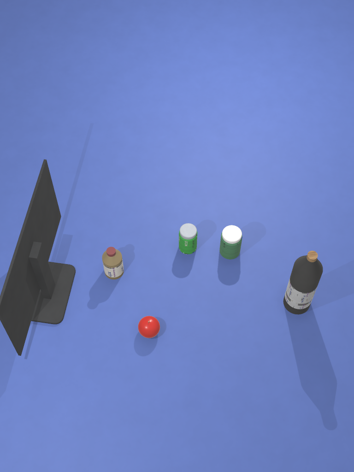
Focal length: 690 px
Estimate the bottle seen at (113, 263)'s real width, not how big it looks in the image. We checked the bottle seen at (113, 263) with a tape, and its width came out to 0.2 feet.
0.2 feet
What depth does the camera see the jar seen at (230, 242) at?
7.4 feet
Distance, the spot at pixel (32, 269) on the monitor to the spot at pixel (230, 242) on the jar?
2.1 feet
